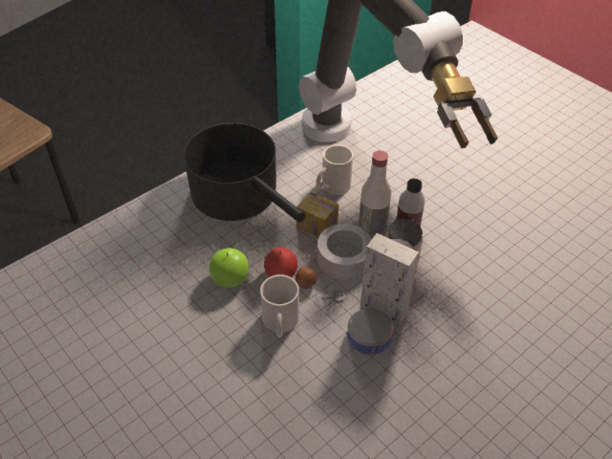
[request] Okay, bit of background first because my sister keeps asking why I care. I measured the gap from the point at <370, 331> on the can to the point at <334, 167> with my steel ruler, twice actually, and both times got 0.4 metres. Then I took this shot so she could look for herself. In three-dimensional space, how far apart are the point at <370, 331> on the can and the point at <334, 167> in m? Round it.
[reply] 0.4 metres
